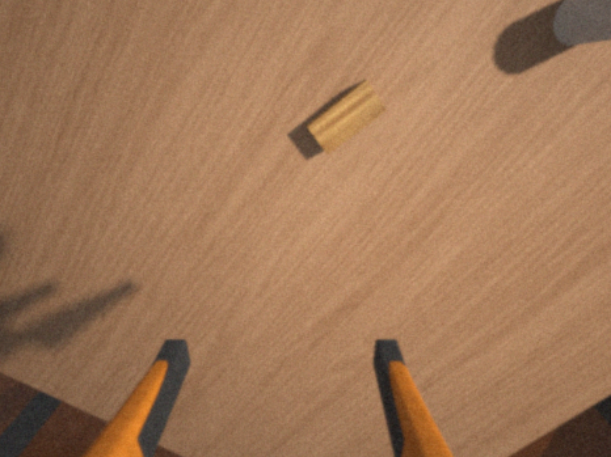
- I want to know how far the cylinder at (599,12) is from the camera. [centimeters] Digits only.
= 22.1
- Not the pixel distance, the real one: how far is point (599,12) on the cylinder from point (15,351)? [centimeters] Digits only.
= 66.3
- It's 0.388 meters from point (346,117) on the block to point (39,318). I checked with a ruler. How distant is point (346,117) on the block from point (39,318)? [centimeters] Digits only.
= 38.8
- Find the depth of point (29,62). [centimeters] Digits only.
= 25.9
